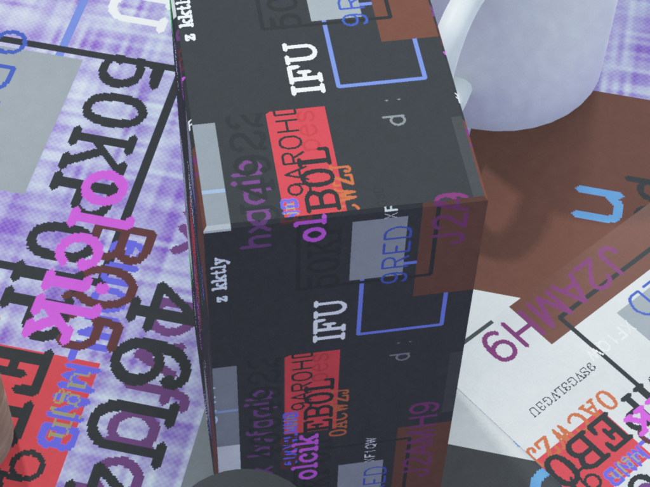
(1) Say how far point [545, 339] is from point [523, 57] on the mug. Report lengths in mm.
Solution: 101
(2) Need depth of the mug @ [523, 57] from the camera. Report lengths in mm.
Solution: 544
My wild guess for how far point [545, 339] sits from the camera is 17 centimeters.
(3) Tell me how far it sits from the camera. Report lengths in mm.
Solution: 517
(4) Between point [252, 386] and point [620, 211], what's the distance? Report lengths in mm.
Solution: 203
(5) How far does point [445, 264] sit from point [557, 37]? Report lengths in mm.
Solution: 194
